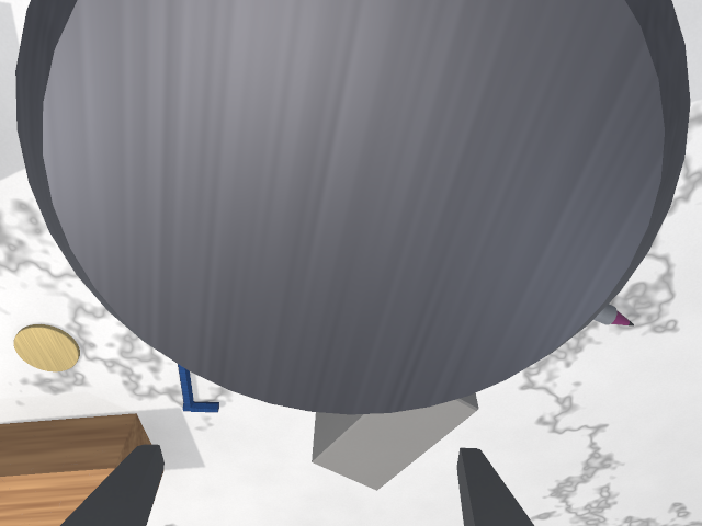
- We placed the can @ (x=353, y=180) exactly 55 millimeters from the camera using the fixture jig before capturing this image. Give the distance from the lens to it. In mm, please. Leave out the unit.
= 55
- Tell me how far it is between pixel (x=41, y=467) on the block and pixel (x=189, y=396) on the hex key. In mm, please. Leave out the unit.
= 63
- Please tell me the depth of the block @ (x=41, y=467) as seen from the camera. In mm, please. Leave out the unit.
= 240
